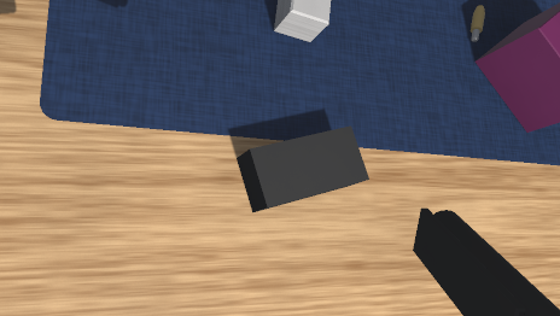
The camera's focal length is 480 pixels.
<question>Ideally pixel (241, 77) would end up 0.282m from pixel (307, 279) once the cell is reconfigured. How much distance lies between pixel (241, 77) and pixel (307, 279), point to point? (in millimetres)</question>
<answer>about 150 millimetres</answer>
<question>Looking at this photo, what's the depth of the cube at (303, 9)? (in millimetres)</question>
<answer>about 350 millimetres</answer>
